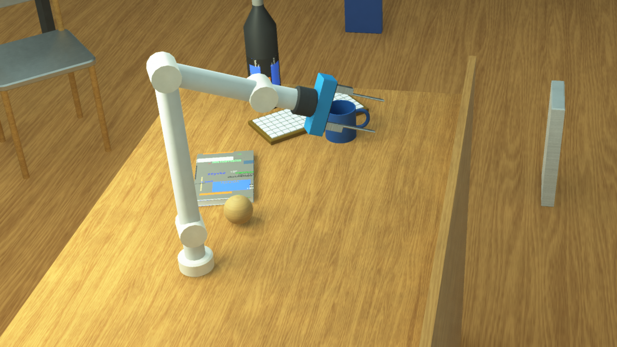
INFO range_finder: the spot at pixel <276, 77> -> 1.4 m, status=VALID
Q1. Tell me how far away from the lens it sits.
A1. 1.4 m

